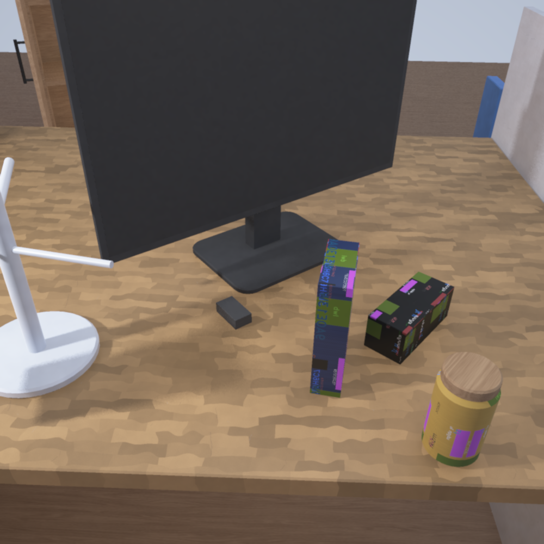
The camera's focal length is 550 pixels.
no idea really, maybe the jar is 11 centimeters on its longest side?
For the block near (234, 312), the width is 3 centimeters.
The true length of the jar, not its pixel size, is 12.3 centimeters.
